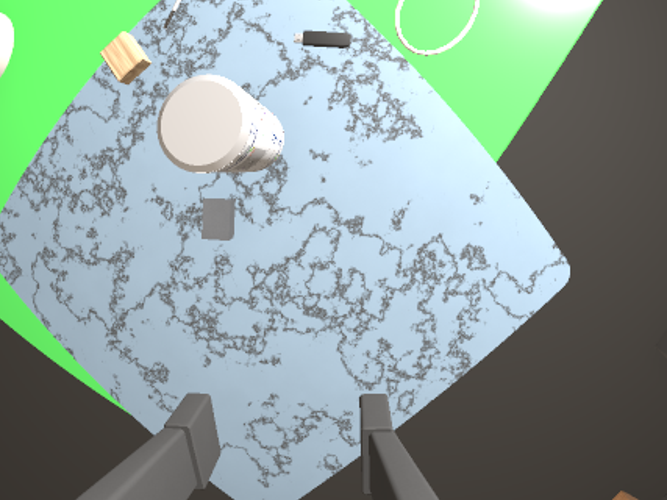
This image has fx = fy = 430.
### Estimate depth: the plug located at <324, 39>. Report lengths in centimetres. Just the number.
32

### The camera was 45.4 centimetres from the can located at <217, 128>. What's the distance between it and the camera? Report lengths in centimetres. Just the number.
45.4

